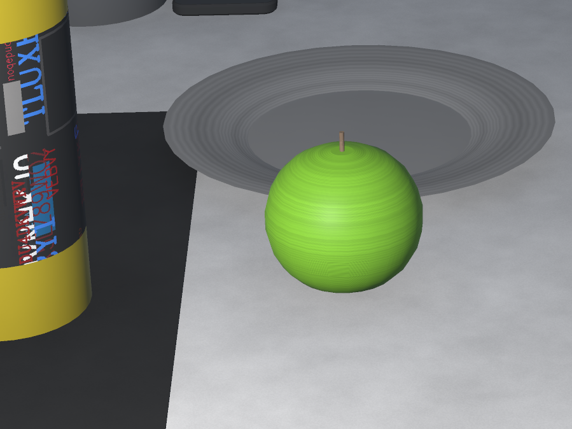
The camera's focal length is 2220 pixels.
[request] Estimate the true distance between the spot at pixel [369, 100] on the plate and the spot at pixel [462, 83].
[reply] I'd say 5.8 cm.
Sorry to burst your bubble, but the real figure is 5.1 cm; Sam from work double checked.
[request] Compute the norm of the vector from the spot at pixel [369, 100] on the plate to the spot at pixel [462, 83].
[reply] Straight line: 5.1 cm.
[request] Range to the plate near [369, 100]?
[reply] The depth is 118.4 cm.
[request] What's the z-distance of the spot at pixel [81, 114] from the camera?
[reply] The depth is 119 cm.
